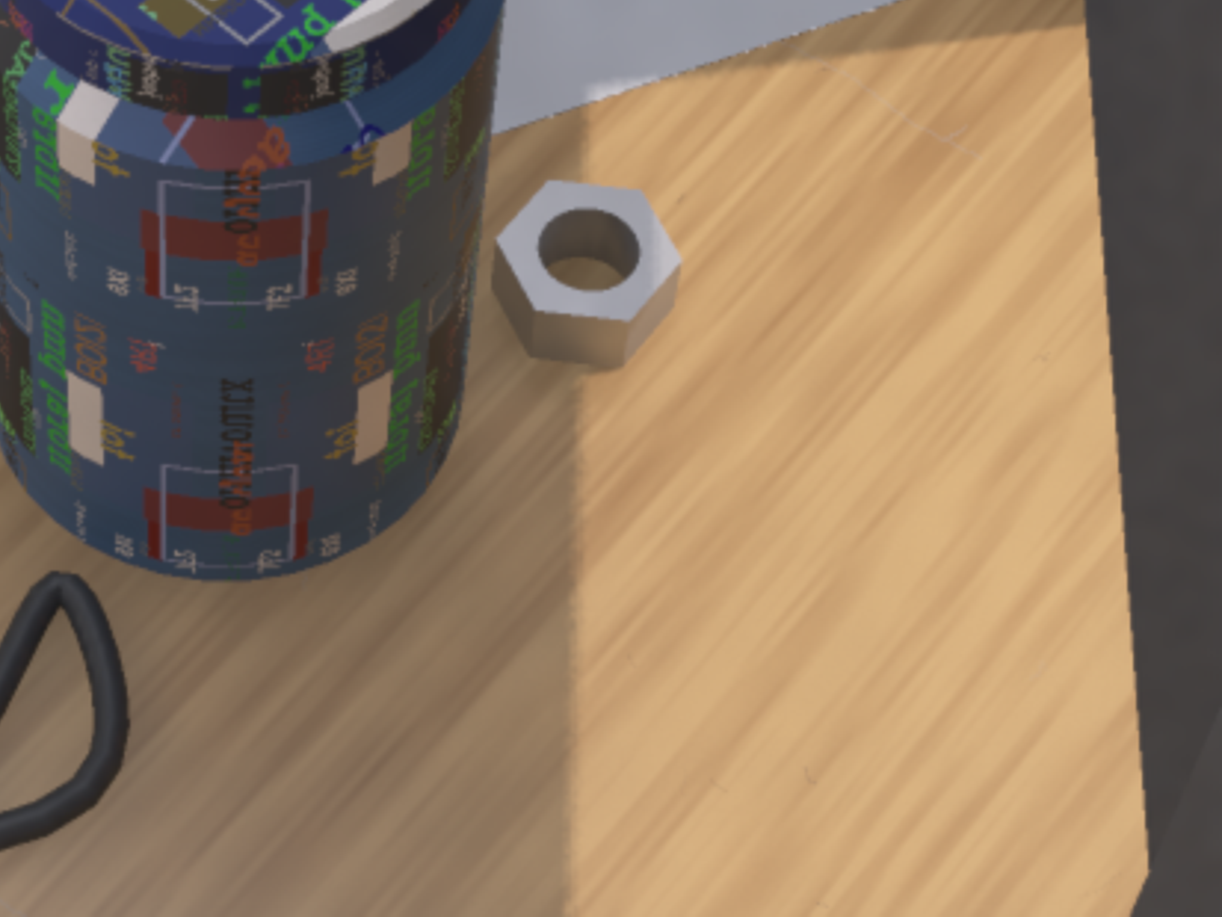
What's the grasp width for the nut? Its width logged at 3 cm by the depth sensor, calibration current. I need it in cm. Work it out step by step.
True span = 3.0 cm, as given
There's nothing to calculate: the width is 3.0 cm.
